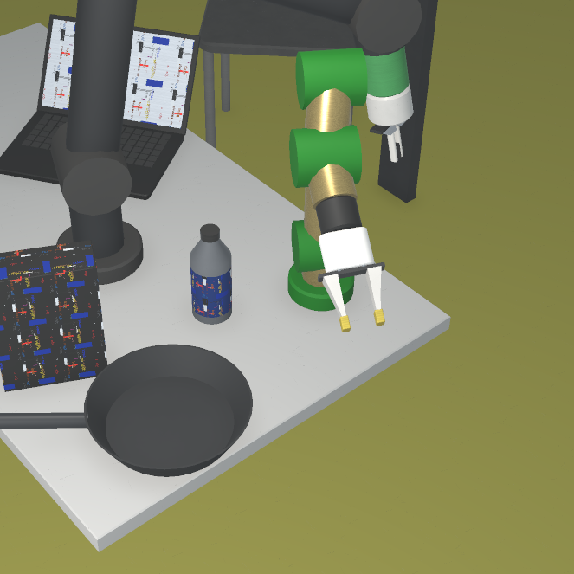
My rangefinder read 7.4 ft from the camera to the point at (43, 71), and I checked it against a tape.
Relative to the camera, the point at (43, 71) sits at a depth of 7.4 ft.
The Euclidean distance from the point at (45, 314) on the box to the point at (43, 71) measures 2.6 ft.
